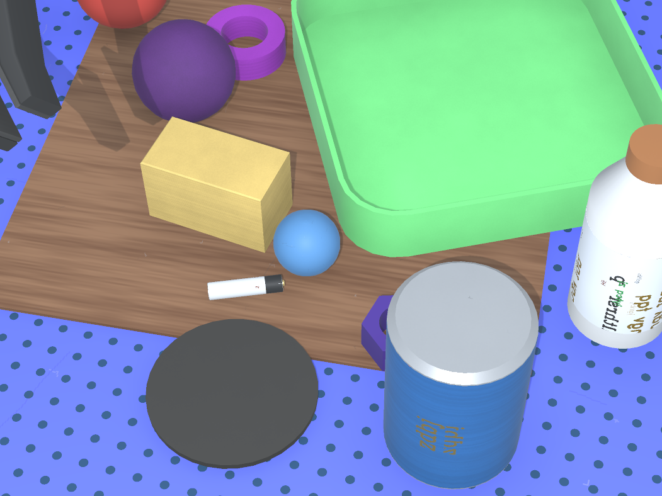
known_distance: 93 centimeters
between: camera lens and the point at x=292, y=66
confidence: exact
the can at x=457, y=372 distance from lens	64.1 centimeters
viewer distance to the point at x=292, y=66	93 centimeters
